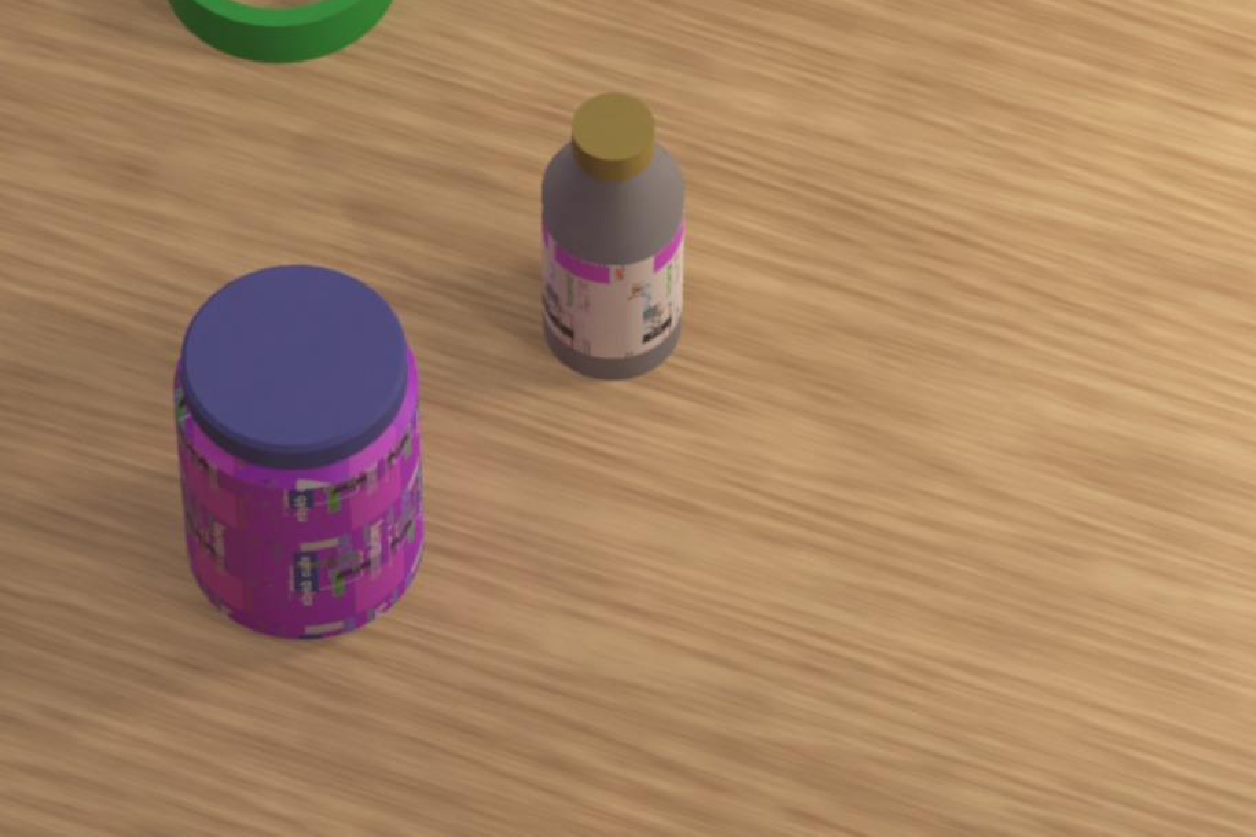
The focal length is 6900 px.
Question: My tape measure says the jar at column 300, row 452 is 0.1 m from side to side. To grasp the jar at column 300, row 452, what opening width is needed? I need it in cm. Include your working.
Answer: Actual size = 10.0 cm (as stated)
Answer: 10.0 cm
